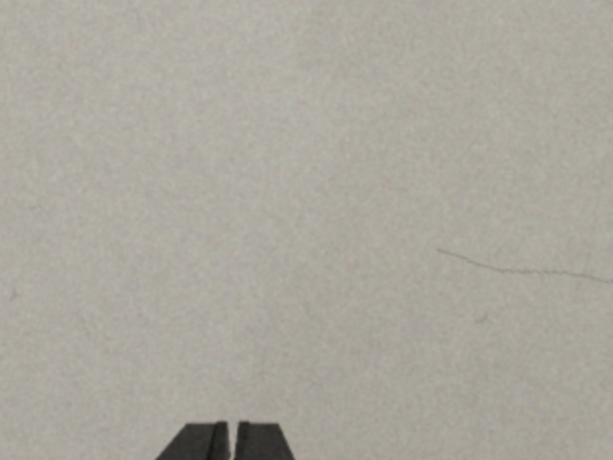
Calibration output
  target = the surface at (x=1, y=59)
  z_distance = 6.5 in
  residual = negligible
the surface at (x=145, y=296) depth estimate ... 6 in
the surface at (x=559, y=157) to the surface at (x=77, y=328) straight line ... 3.7 in
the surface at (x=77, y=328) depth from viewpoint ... 6 in
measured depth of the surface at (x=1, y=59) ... 6.5 in
